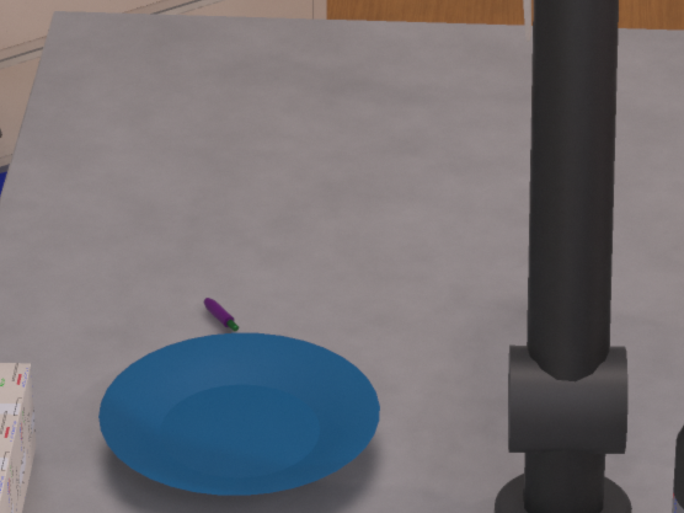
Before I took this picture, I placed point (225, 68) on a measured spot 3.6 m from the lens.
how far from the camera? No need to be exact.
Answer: 3.6 m
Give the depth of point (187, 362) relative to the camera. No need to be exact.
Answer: 3.1 m
